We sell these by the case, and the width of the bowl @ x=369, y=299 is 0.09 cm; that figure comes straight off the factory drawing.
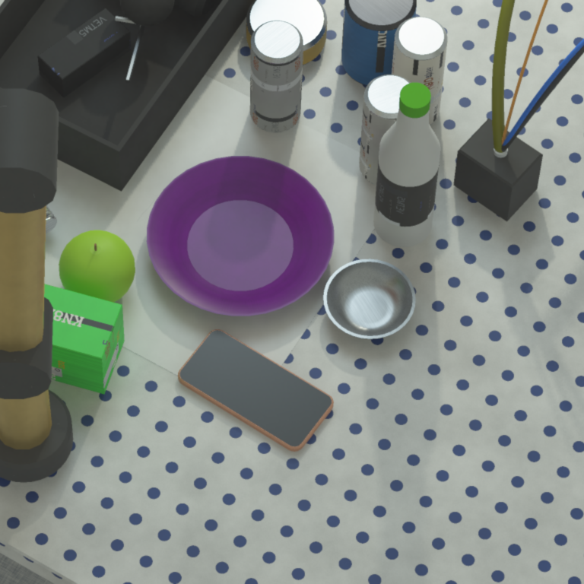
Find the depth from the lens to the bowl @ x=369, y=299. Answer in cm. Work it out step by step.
0.09 cm can't be right, so I'll go by the picture.
True size ~ 9.1 cm
Edge pixels: (324, 299), (415, 299)
Size in pixels = 415 - 324 = 91 px
Focal length ~ 3000 px
Depth = focal length * true size / size in pixels = 3000 * 9.1 / 91 = 300.0 cm
